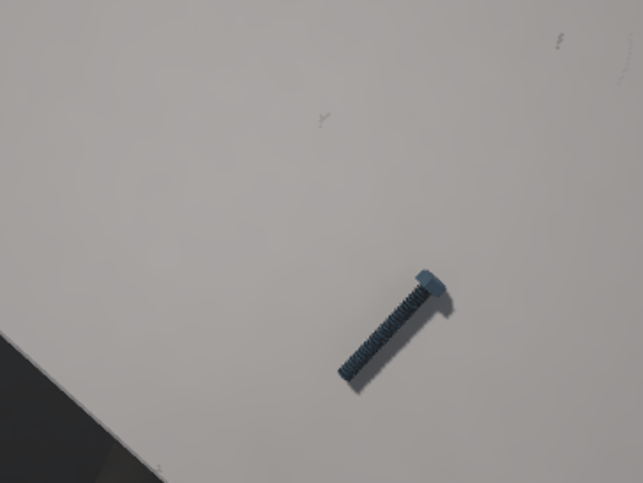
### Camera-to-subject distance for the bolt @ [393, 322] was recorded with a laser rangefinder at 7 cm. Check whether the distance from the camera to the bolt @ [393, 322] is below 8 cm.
Yep

